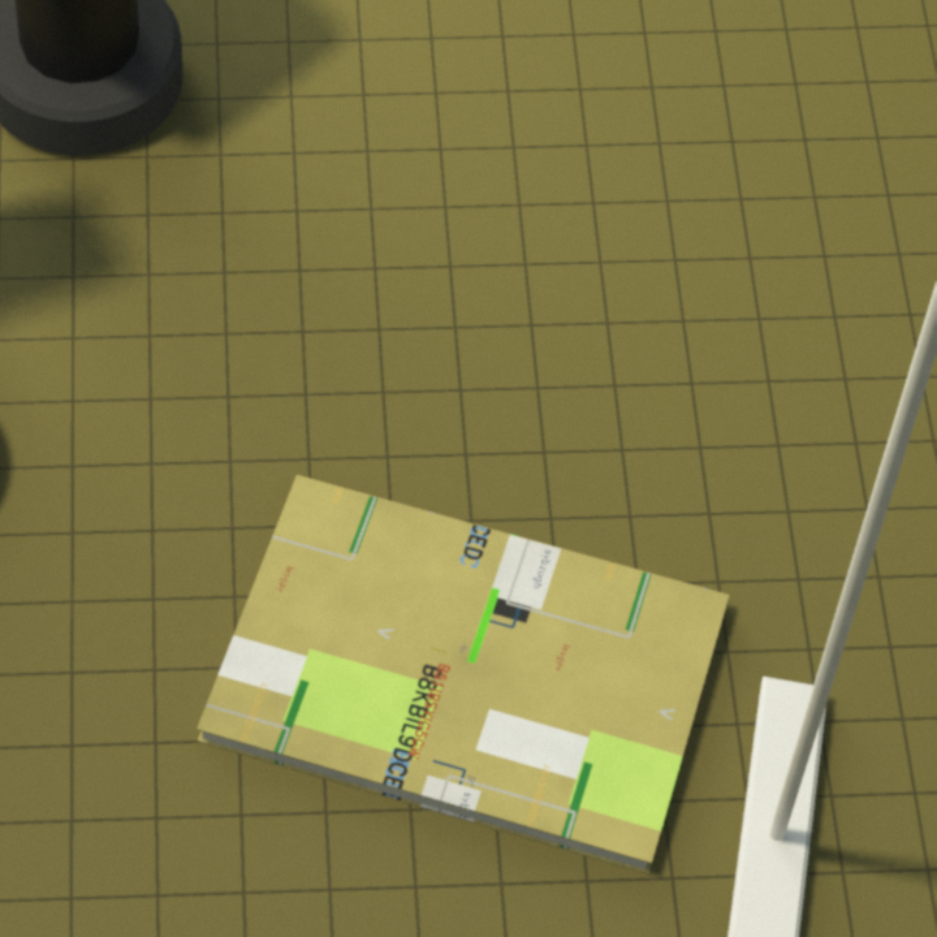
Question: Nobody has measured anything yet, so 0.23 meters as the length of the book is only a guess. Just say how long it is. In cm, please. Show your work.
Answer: Depth: about 138.8 cm
Edges: (244, 605), (688, 734)
Span in pixels = sqrt((688 - 244)^2 + (734 - 605)^2) = 462 px
Focal length: about 3010 px
Physical span = depth * span in pixels / focal length = 138.8 * 462 / 3010 = 21.3 cm
